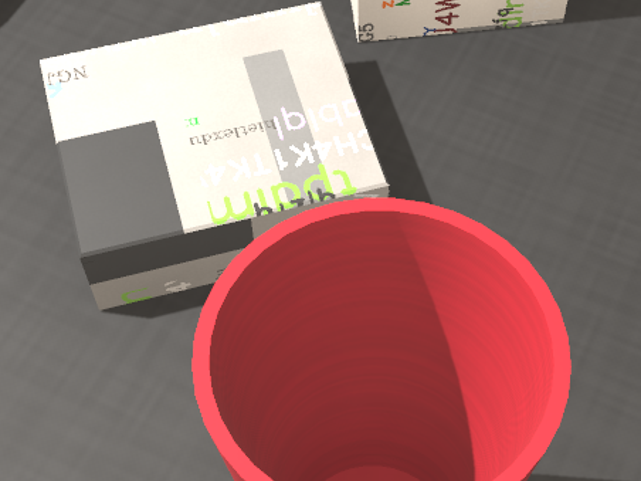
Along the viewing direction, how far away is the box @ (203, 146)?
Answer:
33.1 centimetres.
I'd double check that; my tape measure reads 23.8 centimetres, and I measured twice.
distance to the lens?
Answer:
23.8 centimetres from the camera.
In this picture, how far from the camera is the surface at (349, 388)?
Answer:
The depth is 19.5 centimetres.
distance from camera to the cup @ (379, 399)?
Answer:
That's 19.9 centimetres.
